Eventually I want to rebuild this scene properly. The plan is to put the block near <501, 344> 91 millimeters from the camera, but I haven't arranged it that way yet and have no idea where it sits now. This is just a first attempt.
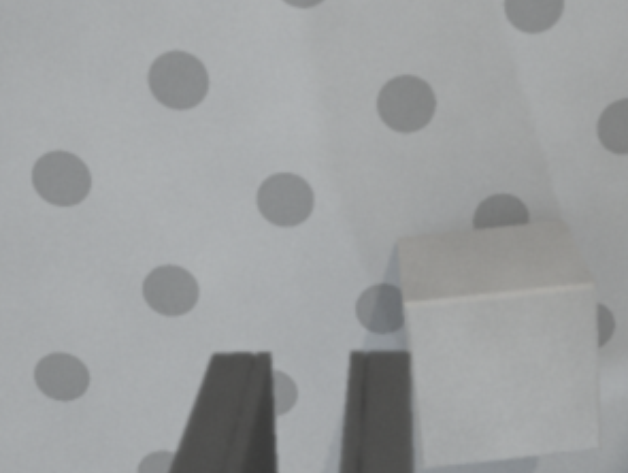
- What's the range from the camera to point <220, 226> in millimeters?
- 206 millimeters
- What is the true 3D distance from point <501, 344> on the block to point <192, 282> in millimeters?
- 63 millimeters
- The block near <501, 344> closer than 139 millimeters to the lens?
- no
